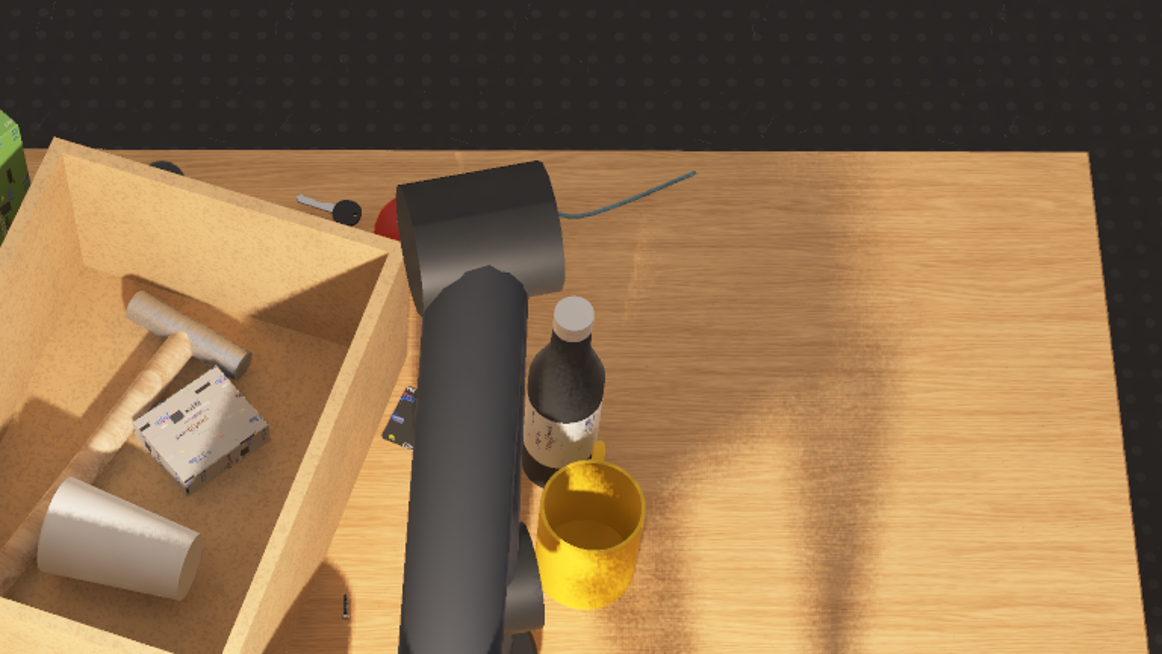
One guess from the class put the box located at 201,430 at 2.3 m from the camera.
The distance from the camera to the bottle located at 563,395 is 2.1 m.
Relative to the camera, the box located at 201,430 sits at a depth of 2.2 m.
